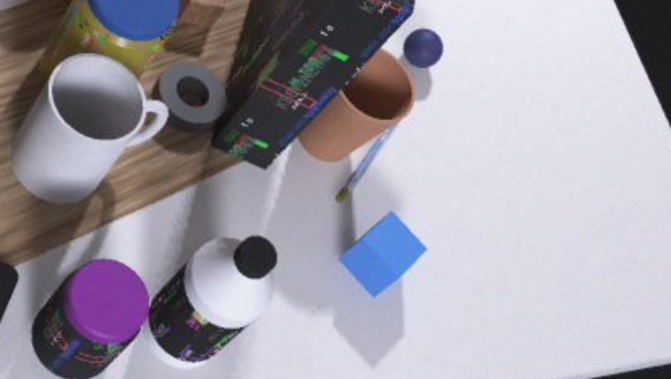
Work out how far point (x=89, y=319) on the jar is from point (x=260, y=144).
0.281 m
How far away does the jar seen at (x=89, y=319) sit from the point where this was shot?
0.995 m
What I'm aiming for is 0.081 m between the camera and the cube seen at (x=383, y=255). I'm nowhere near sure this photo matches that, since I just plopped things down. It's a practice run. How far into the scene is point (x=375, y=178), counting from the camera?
1.303 m
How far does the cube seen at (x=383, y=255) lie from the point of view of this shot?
1.207 m
